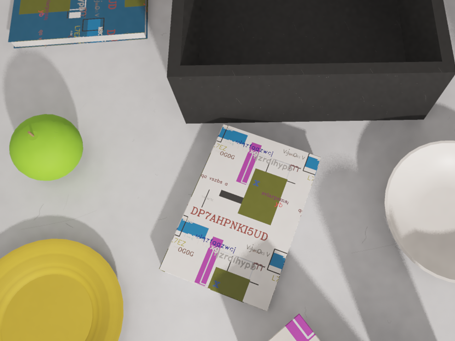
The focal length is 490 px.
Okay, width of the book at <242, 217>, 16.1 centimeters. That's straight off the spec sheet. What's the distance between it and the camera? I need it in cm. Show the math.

True size ≈ 16.1 cm (your figure)
Edges: (191, 196), (294, 234)
Size in pixels = √((294 − 191)² + (234 − 196)²) = 110 px
Distance = focal length × true size ÷ size in pixels = 490 × 16.1 ÷ 110 = 71.7 cm
